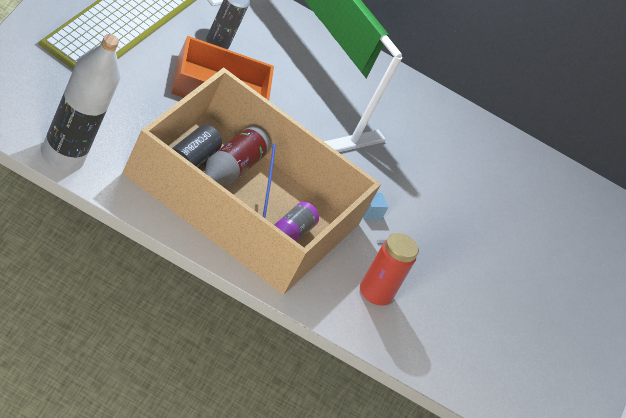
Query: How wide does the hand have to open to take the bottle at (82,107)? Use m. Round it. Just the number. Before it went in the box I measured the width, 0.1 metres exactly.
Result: 0.1
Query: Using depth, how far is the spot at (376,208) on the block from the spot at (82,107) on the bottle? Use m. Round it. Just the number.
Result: 0.8
